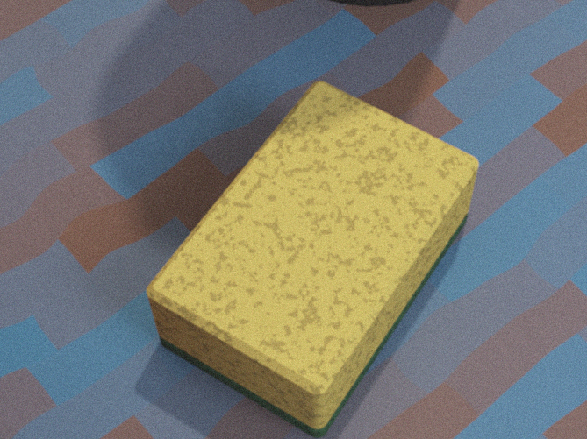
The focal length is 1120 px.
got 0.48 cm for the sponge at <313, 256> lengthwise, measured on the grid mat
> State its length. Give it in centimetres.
I think there's been a mix-up: it looks like 9.2 cm, not 0.48 cm.
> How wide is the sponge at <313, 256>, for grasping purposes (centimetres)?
6.4 cm
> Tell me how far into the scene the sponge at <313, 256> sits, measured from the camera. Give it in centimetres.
30.5 cm
